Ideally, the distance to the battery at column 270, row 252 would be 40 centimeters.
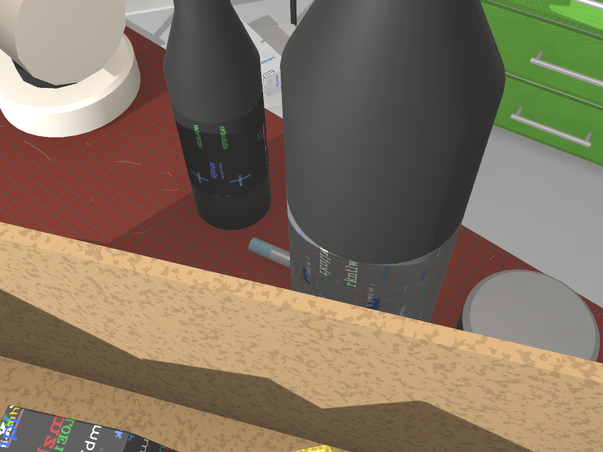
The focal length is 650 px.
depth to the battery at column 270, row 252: 47 centimeters
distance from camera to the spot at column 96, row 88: 54 centimeters
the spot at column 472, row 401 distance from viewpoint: 29 centimeters
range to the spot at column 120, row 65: 55 centimeters
